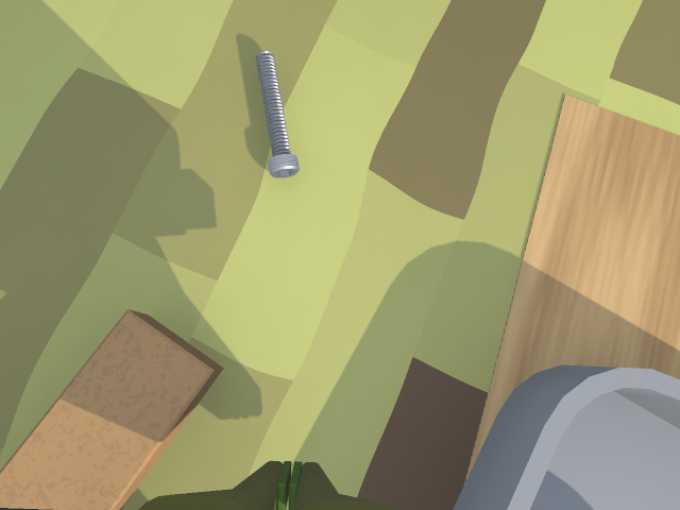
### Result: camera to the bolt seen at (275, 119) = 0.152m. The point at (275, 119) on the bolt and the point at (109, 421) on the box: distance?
0.092m

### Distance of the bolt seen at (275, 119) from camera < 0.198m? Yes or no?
Yes

